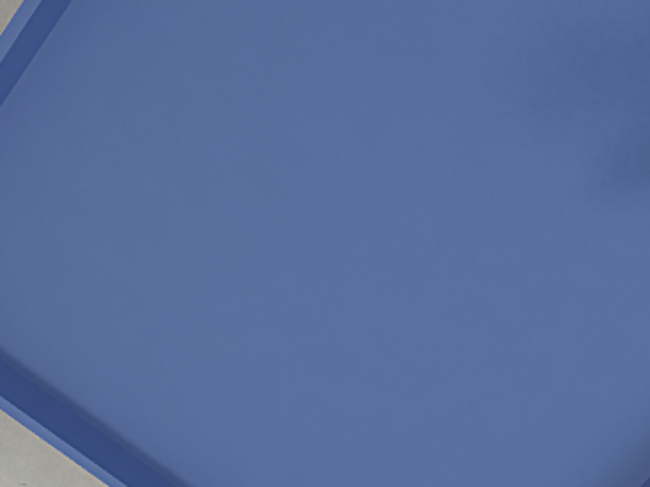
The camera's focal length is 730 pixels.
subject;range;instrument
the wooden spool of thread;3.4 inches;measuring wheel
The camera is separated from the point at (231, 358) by 10.8 inches.
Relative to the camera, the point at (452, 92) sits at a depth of 9.5 inches.
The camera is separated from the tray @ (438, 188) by 9.8 inches.
